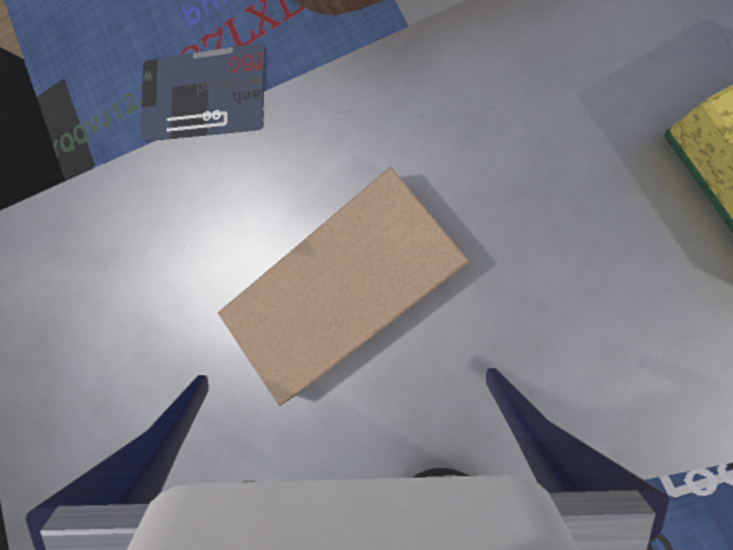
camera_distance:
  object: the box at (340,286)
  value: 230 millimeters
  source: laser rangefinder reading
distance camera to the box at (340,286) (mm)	230
